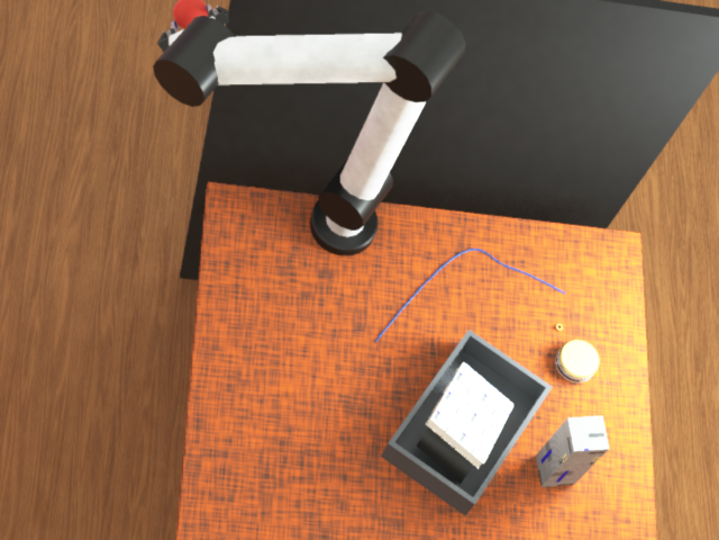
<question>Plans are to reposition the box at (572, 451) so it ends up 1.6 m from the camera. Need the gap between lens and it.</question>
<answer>2.88 m from the camera.</answer>
